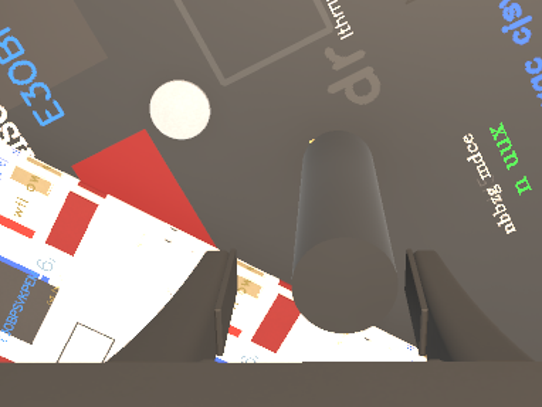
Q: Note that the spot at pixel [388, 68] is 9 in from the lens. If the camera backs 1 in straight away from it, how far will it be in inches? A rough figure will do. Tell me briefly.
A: That comes to 10 in.
